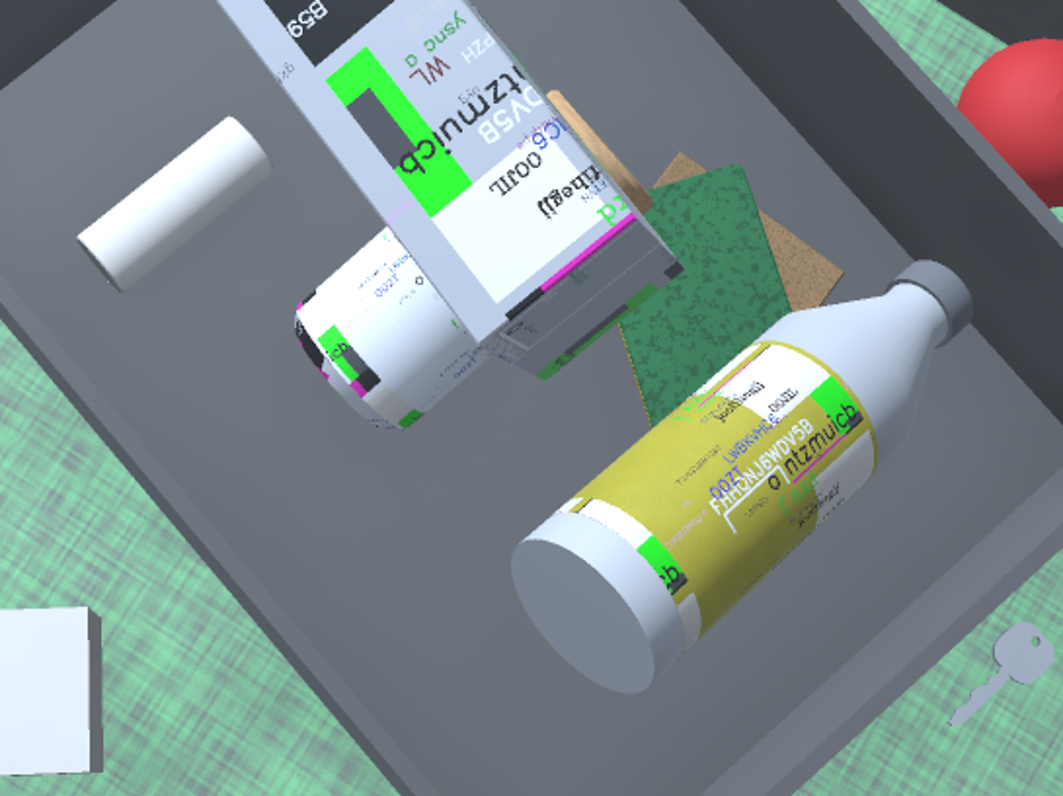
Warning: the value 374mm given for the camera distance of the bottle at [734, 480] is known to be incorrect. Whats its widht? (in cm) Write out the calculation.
Distance: about 74.5 cm
Endpoints: (694, 394), (814, 527)
Apparent size = sqrt((814 - 694)^2 + (527 - 394)^2) = 179 px
Focal length: about 2220 px
Actual size = distance * apparent size / focal length = 74.5 * 179 / 2220 = 6.0 cm
